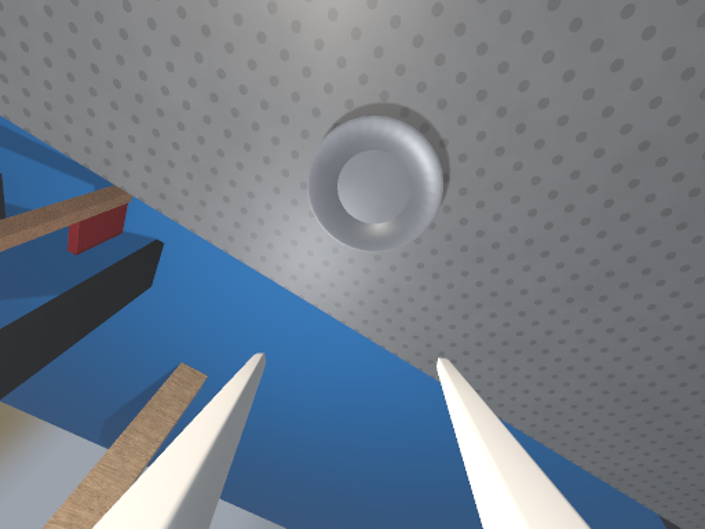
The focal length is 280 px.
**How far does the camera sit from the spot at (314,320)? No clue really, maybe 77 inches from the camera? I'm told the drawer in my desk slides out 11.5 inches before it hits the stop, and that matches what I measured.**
68.2 inches

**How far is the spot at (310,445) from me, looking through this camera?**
98.5 inches

